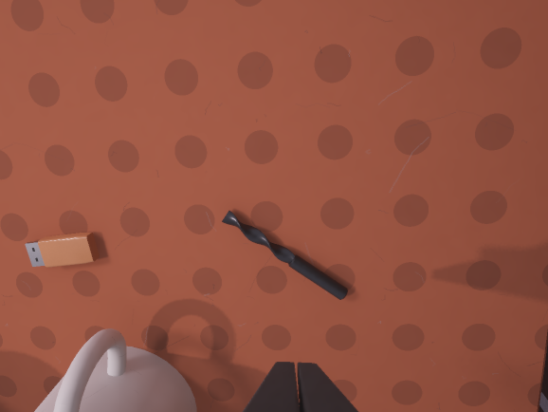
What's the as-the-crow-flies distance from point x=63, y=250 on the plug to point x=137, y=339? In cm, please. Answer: 6.8
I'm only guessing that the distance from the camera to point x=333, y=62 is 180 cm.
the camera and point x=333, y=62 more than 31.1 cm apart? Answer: no
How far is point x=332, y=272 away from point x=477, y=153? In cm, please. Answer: 9.1
